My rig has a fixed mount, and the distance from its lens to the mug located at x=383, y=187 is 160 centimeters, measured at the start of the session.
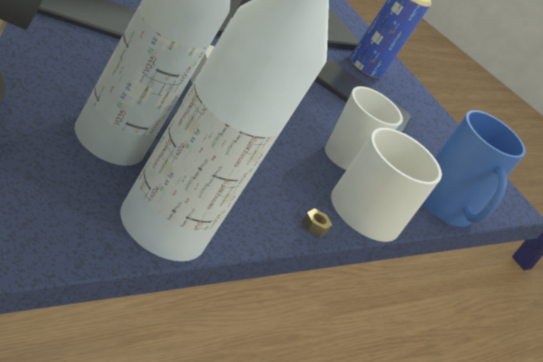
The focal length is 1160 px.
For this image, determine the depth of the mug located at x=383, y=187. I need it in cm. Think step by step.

Depth ≈ 160.0 cm (given)
Answer: 160.0 cm
